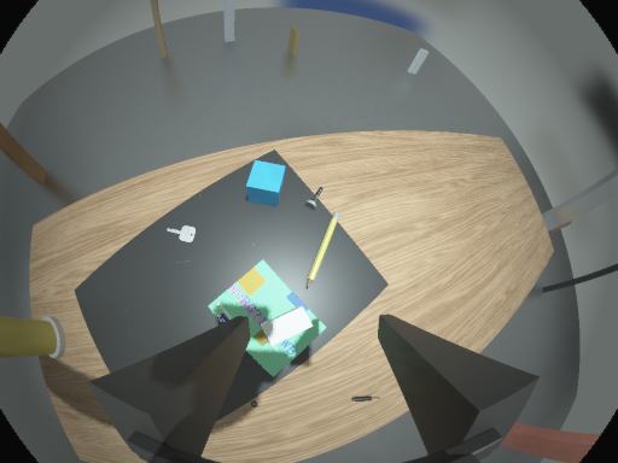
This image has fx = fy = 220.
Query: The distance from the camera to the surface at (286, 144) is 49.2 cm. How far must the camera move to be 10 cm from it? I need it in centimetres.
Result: 39.2
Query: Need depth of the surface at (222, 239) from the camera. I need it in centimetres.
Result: 39.1
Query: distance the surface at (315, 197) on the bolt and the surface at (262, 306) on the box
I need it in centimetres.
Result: 23.7
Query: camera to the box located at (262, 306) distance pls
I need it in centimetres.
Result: 30.6
